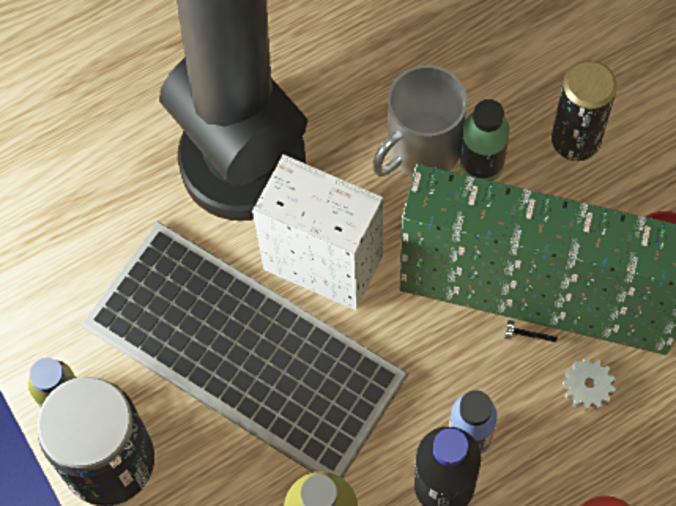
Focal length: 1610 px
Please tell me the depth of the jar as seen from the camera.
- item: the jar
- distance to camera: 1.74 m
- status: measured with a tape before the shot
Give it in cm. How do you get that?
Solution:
Depth = 174.0 cm (from the question)
No estimate is needed, so the answer is 174.0 cm.
